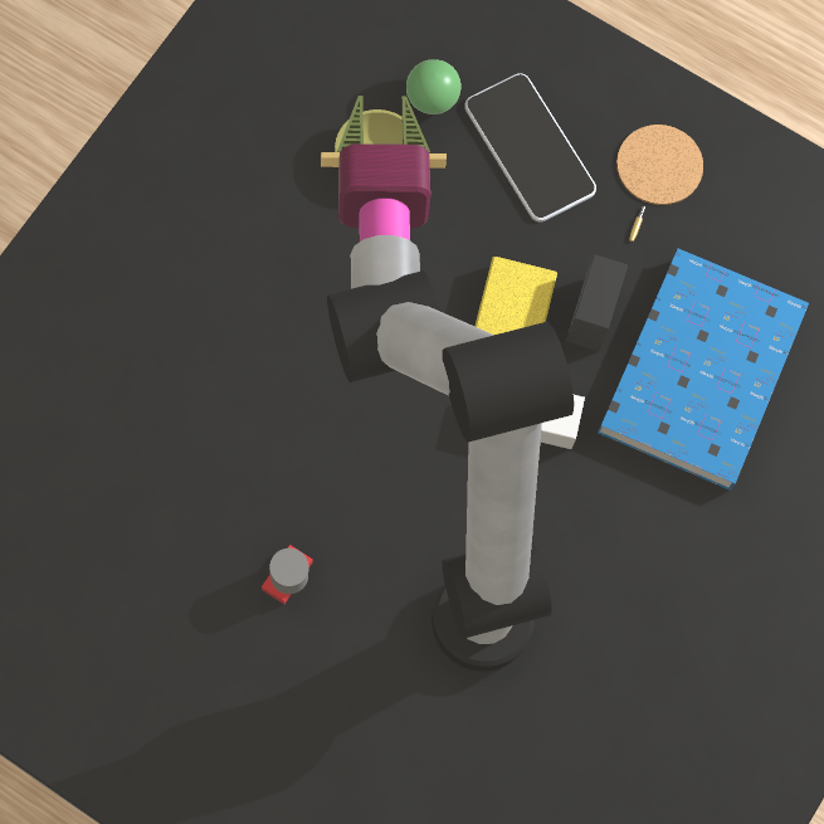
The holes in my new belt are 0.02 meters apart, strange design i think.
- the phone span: 0.15 meters
